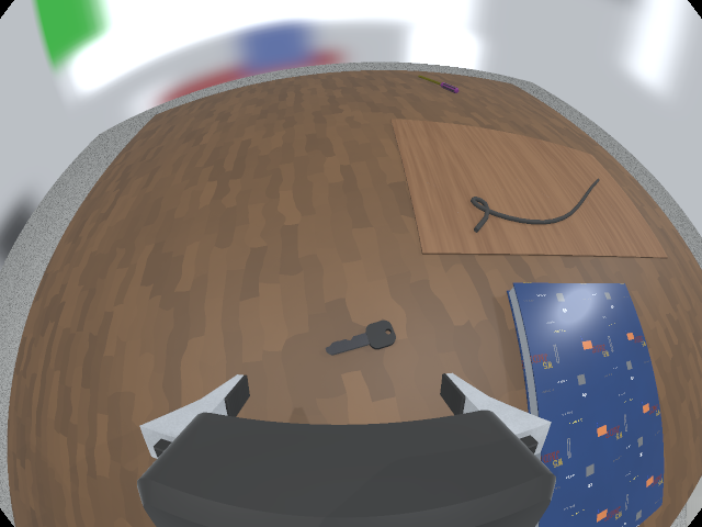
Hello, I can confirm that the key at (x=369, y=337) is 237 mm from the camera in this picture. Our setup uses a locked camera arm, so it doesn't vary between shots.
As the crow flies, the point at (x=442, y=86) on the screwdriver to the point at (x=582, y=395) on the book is 895 mm.
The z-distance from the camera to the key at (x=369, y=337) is 237 mm.
